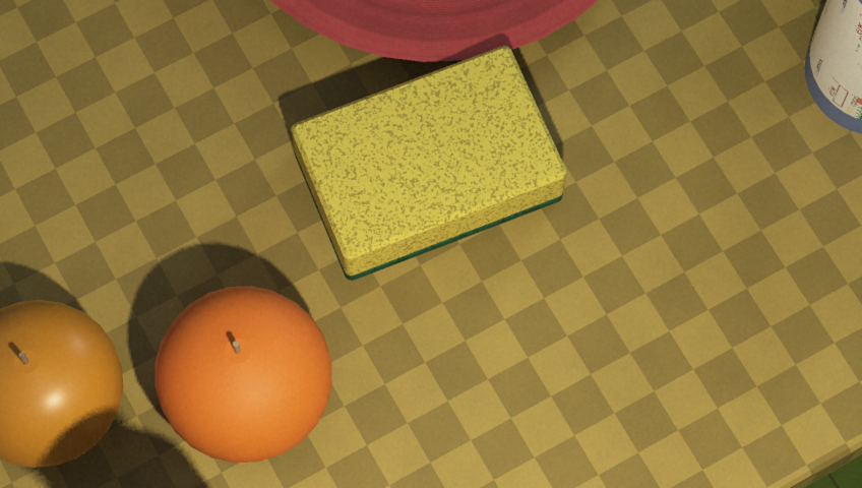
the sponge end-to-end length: 0.11 metres.
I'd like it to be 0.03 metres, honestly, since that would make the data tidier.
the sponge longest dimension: 0.11 metres.
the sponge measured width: 0.07 metres.
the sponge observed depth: 0.99 metres.
